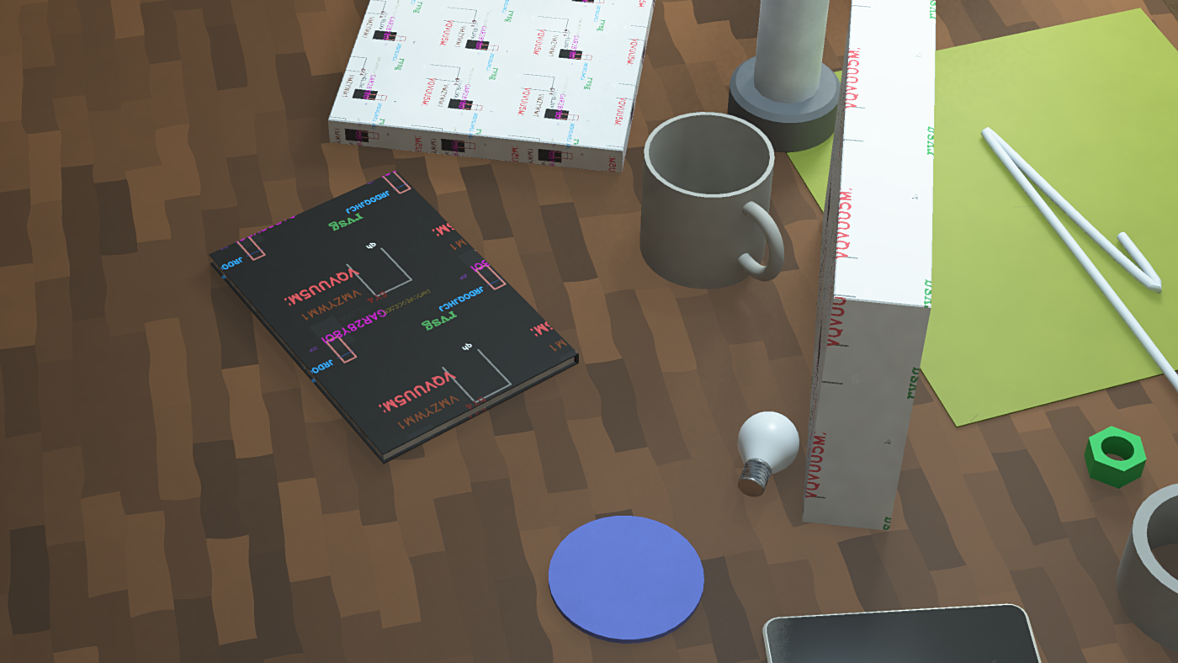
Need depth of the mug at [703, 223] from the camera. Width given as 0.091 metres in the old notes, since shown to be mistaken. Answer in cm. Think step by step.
Real span ≈ 8.6 cm
Endpoints: (641, 207), (770, 193)
Span in the image = √((770 − 641)² + (207 − 193)²) = 130 px
Focal length ≈ 2110 px
Distance = focal length × real span / span in the image = 2110 × 8.6 / 130 = 139.6 cm
